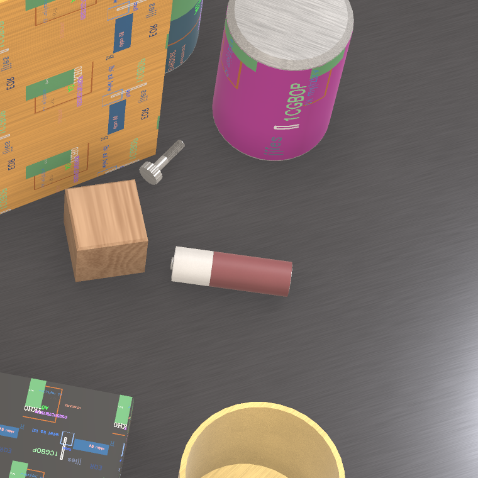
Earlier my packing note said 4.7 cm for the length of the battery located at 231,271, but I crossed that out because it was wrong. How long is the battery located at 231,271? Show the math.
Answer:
Depth ≈ 115.3 cm
Edges: (171, 263), (290, 279)
Apparent size = √((290 - 171)² + (279 - 263)²) = 120 px
Focal length ≈ 1950 px
Real size = depth · apparent size / focal length = 115.3 · 120 / 1950 = 7.1 cm
